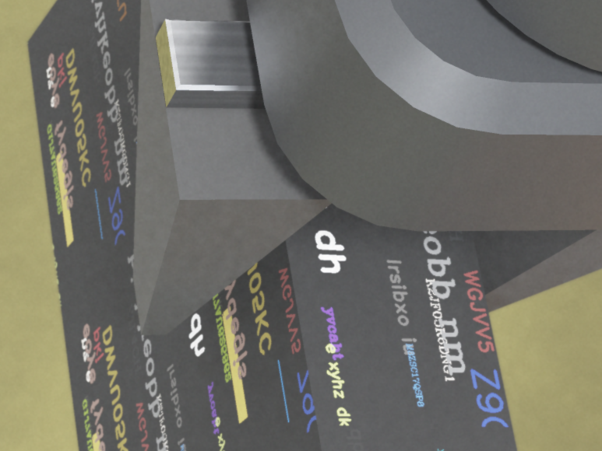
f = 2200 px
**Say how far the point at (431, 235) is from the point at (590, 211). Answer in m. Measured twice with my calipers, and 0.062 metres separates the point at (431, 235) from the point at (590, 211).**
0.062 metres

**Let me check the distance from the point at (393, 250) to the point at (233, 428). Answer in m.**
0.032 metres

